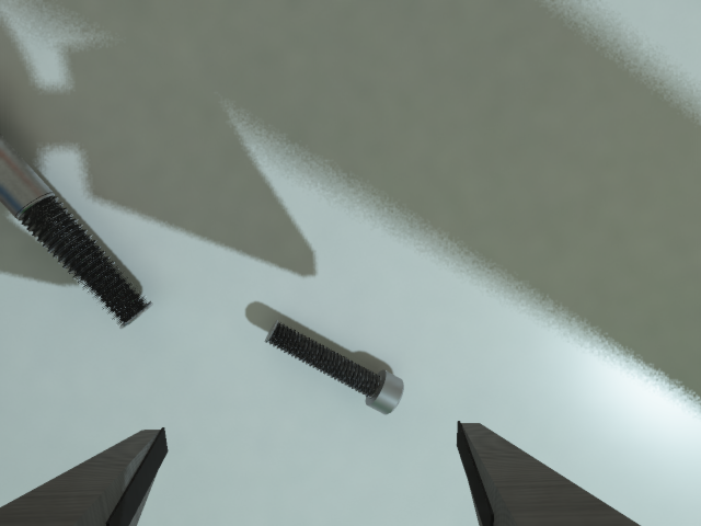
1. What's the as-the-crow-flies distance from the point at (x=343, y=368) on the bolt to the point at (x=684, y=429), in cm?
12.2 cm
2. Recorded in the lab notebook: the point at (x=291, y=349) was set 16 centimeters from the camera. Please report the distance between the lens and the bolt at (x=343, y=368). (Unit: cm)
16.3 cm
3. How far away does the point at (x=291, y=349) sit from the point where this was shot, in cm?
16 cm
